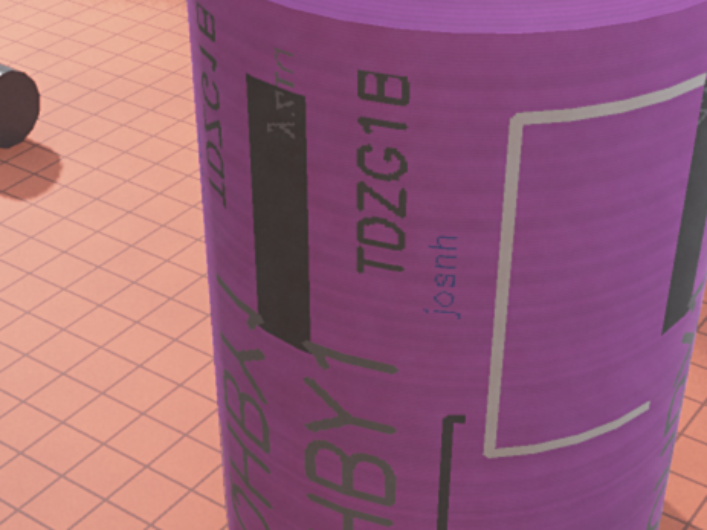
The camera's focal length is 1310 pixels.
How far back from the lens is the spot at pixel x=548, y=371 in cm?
19.8 cm
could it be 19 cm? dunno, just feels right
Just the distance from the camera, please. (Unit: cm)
19.8 cm
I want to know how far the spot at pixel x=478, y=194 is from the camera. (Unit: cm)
17.9 cm
